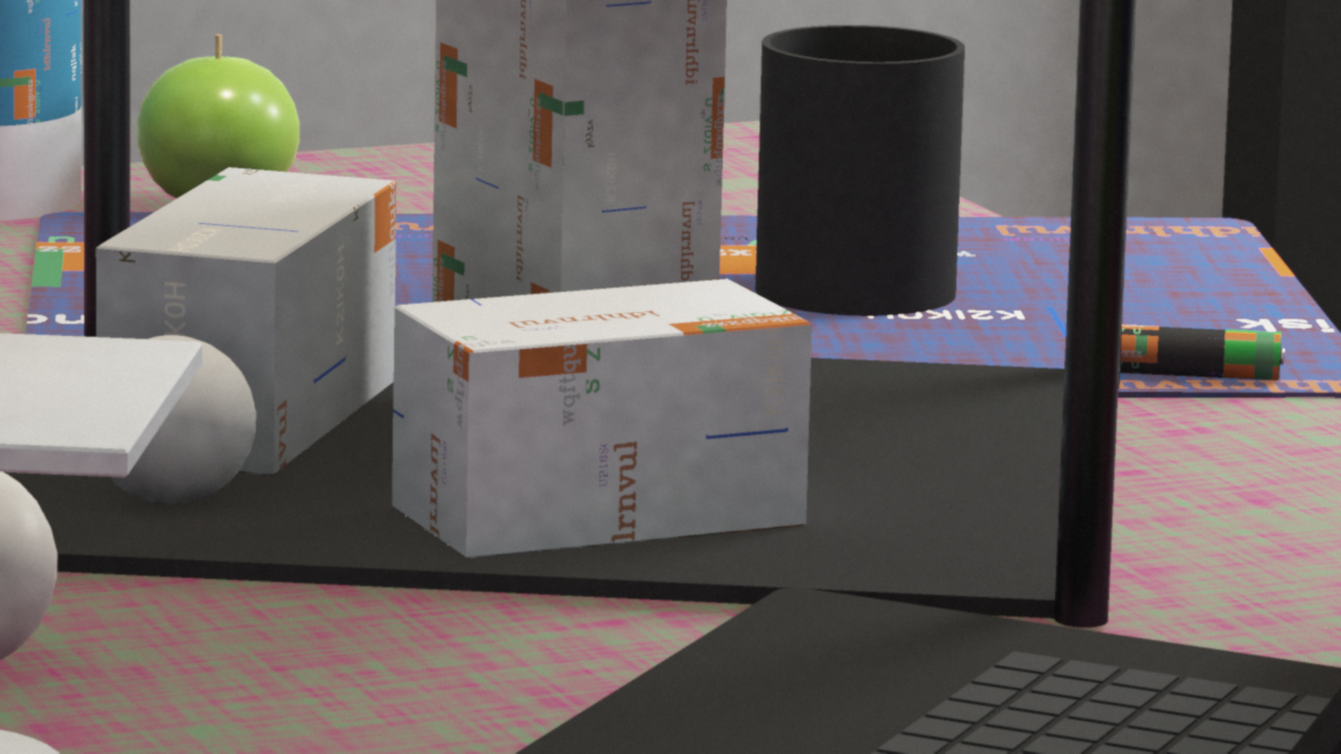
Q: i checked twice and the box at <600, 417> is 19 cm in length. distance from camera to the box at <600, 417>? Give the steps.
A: Physical size ≈ 19.0 cm (your figure)
Edge pixels: (393, 435), (809, 402)
Size in pixels = √((809 - 393)² + (435 - 402)²) = 417 px
Focal length ≈ 5730 px
Depth = focal length × physical size / size in pixels = 5730 × 19.0 / 417 = 261.1 cm
